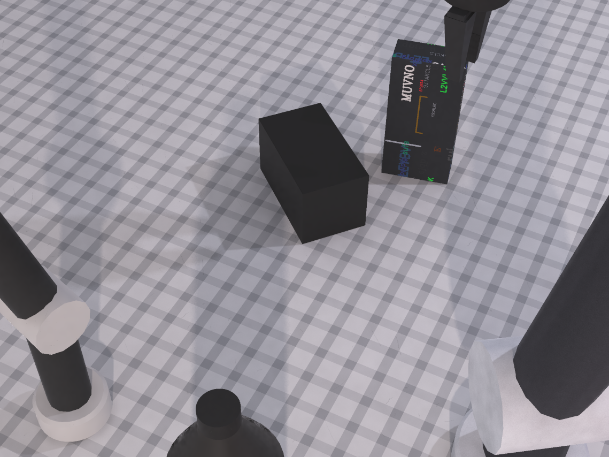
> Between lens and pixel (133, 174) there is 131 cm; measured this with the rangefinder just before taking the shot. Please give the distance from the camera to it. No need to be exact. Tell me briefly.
The stated value is 131 cm.
